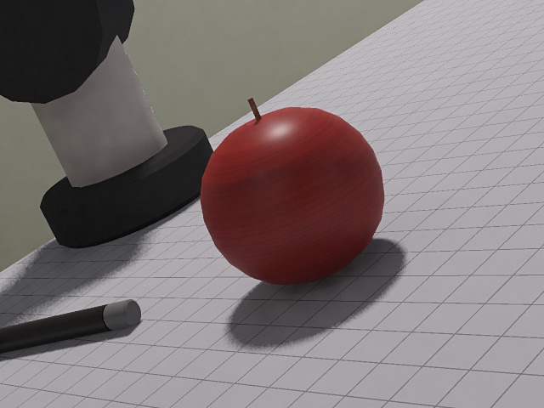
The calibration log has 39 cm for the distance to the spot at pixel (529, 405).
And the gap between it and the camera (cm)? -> 39
